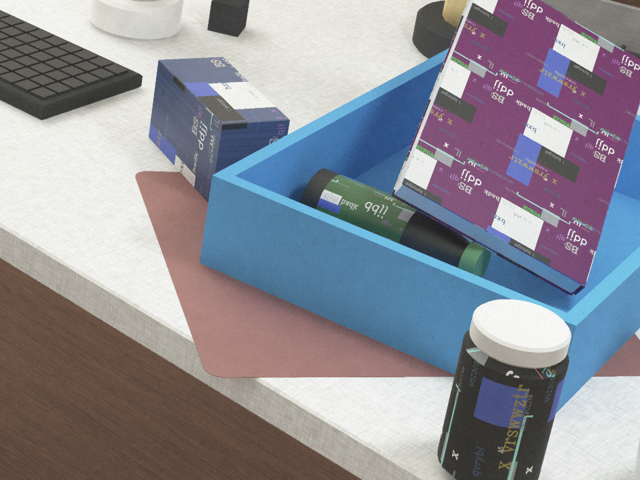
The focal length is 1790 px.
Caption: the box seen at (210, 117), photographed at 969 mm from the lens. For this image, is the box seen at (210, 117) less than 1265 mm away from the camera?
Yes
